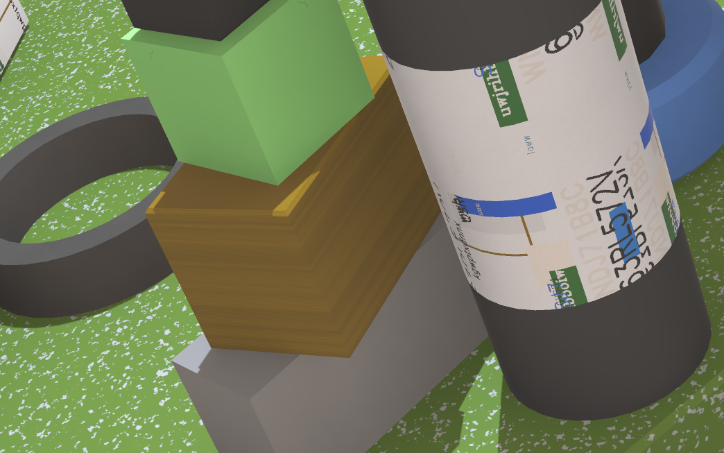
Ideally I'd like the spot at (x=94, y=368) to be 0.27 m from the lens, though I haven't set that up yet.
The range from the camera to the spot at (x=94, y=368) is 0.56 m.
